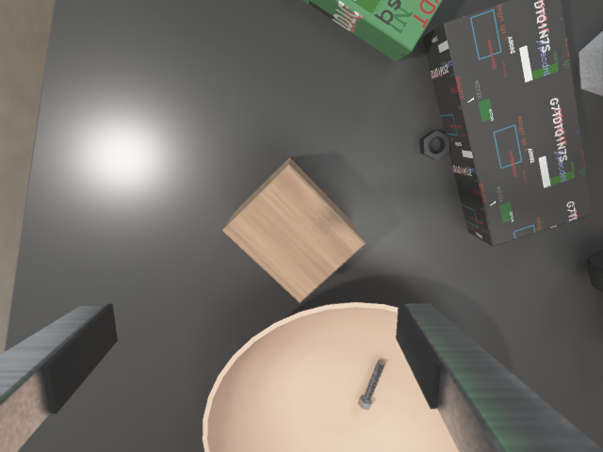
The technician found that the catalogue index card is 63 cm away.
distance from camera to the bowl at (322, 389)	29 cm
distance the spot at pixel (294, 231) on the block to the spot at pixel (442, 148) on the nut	11 cm
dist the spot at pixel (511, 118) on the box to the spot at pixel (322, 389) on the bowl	23 cm
